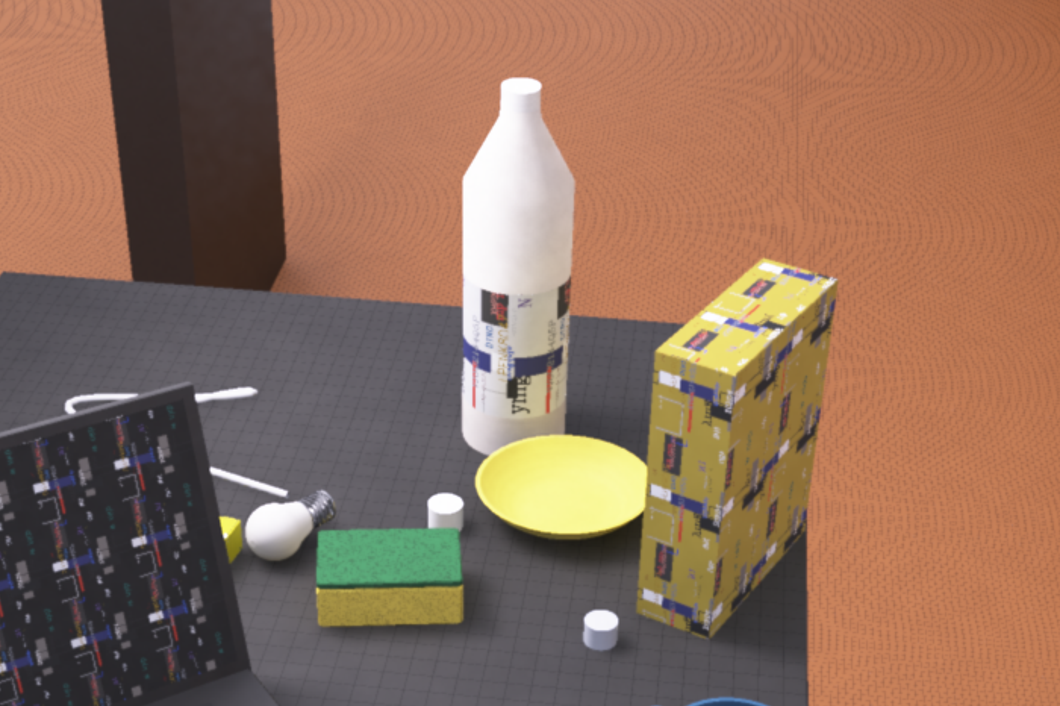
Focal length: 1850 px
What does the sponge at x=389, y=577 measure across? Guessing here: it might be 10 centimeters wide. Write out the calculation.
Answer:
Depth ≈ 135.4 cm
Edge pixels: (316, 578), (460, 575)
Size in pixels = √((460 − 316)² + (578 − 575)²) = 144 px
True size = depth × size in pixels / focal length = 135.4 × 144 / 1850 = 10.5 cm
